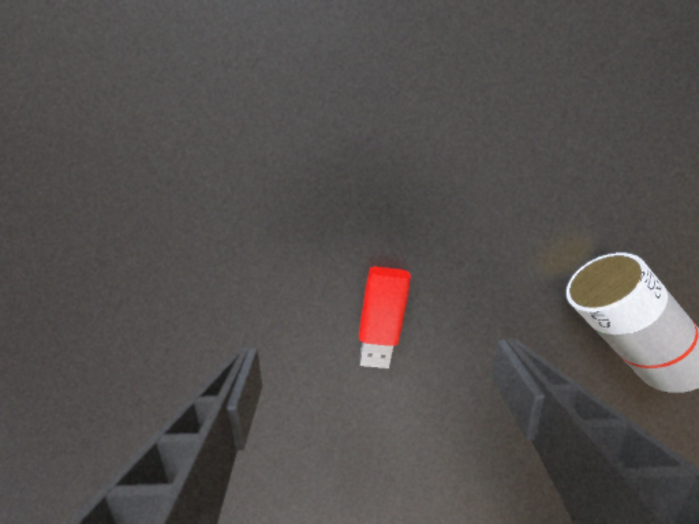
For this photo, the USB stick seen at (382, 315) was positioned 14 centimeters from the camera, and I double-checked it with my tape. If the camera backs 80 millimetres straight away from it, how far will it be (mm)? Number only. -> 220
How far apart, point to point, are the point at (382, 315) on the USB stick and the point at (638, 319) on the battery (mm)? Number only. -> 83
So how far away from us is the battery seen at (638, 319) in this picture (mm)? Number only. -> 121
